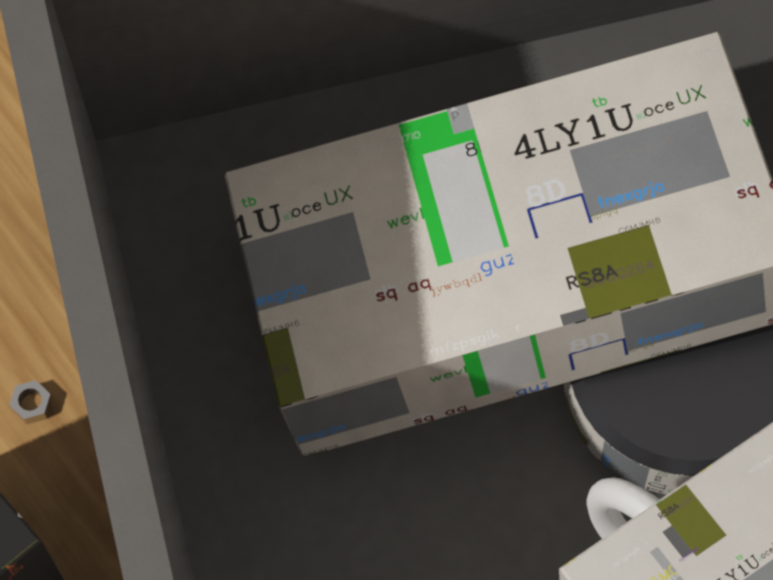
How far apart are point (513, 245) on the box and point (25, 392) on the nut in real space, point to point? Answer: Approximately 187 mm
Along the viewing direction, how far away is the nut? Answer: Approximately 917 mm
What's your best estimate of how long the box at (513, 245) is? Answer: Approximately 177 mm
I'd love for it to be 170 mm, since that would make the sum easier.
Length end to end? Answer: Approximately 177 mm
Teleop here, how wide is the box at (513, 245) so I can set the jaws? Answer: Approximately 102 mm
